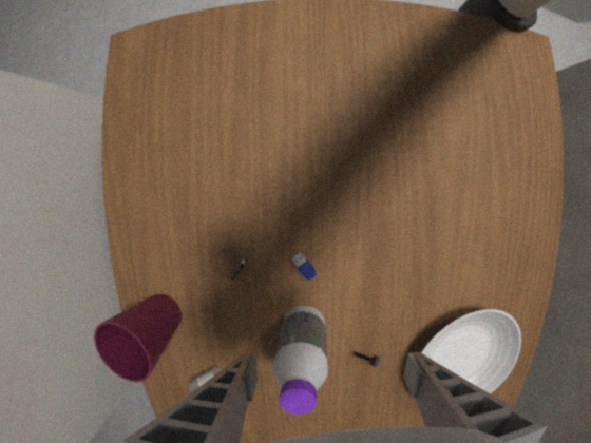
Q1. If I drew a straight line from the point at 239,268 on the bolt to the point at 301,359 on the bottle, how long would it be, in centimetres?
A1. 13.2 centimeters

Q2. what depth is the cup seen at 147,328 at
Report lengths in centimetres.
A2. 26.3 centimeters

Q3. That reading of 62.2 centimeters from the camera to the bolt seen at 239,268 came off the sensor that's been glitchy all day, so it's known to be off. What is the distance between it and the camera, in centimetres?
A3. 32.7 centimeters

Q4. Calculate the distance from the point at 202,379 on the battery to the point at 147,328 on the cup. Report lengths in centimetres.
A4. 12.9 centimeters

